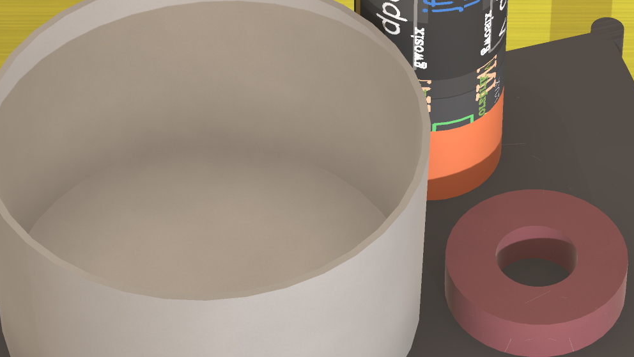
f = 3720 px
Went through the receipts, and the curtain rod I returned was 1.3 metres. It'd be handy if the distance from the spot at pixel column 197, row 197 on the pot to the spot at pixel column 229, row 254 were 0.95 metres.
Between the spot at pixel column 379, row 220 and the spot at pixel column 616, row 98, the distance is 0.12 metres.
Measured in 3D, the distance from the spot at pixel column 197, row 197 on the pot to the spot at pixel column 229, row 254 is 0.03 metres.
